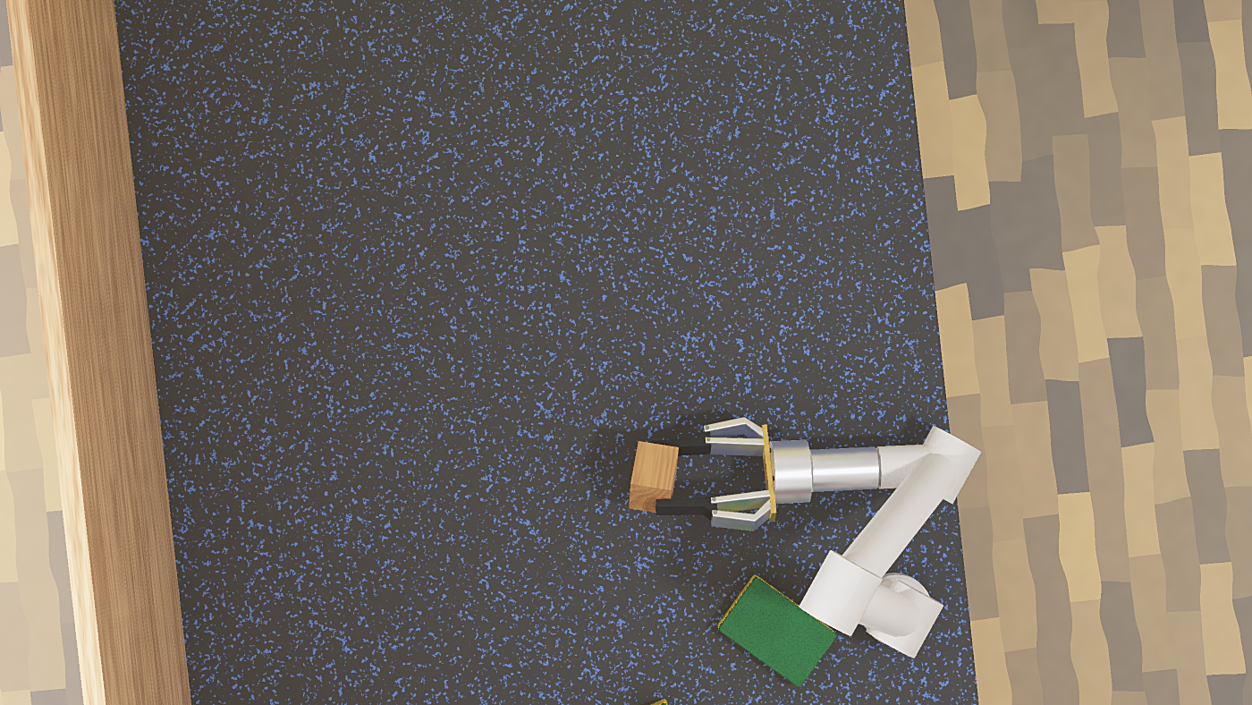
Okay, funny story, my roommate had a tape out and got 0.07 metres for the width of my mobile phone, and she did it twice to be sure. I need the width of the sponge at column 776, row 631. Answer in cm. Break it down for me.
Distance ≈ 304.7 cm
Endpoints: (757, 658), (796, 604)
Apparent size = √((796 - 757)² + (658 - 604)²) = 67 px
Focal length ≈ 2810 px
Actual size = distance × apparent size / focal length = 304.7 × 67 / 2810 = 7.3 cm
